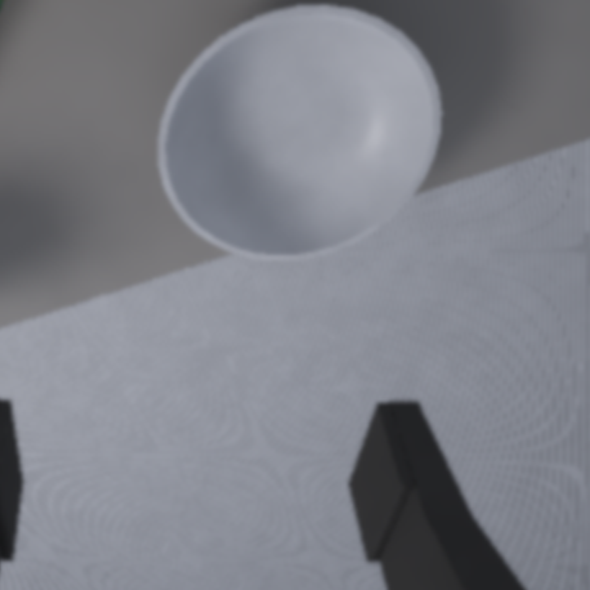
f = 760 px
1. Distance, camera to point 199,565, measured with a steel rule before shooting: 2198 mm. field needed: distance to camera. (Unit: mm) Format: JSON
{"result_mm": 2198}
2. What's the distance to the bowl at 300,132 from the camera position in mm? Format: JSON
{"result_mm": 347}
